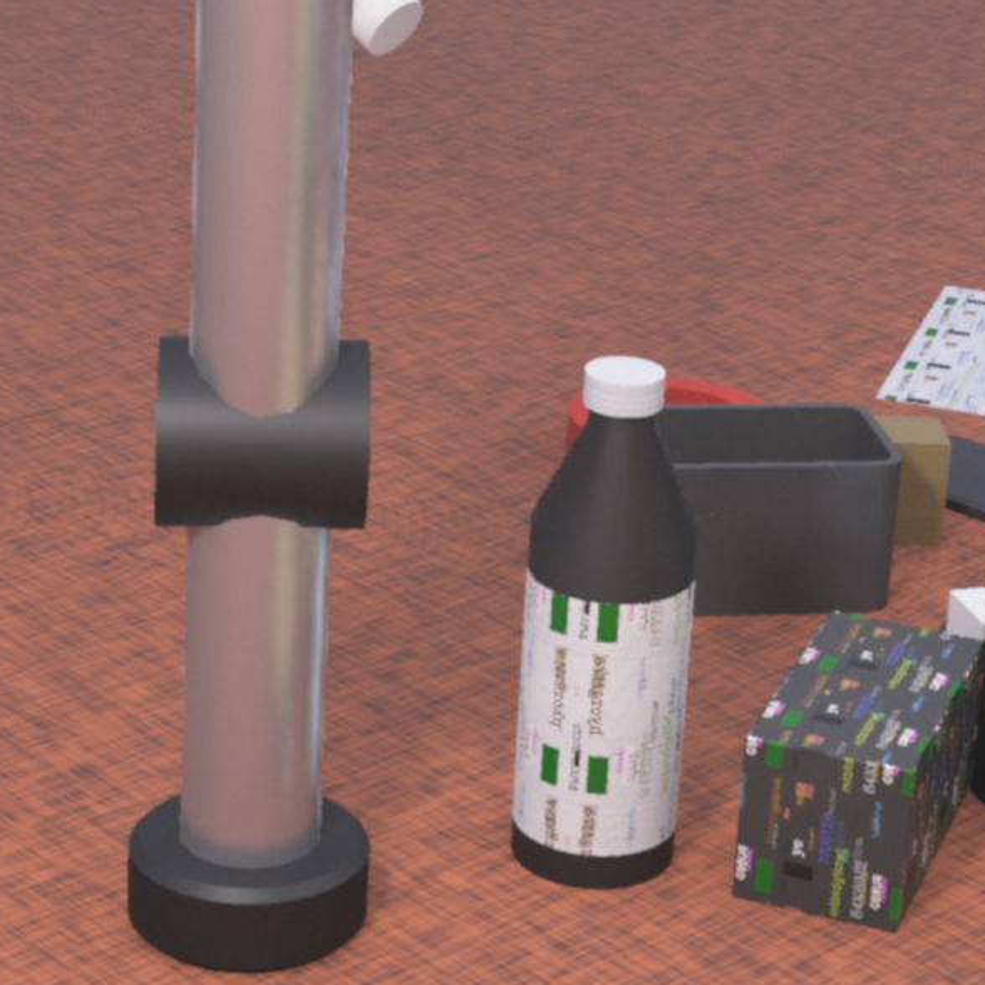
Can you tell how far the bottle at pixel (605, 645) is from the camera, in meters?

It's about 1.2 m away.

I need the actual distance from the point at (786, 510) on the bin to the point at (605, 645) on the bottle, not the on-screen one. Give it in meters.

It's about 0.28 m.

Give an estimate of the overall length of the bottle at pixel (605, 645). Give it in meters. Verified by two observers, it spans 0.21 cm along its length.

About 0.21 m, going by the photo. Is 0.21 cm a typo?

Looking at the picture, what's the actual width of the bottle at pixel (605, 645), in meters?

Maybe 0.06 m.

